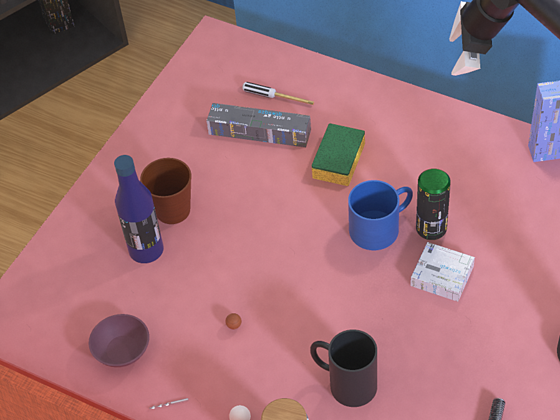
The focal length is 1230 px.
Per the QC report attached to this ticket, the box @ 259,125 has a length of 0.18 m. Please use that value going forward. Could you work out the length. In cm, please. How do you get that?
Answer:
Real size ≈ 18.0 cm (your figure)
Answer: 18.0 cm
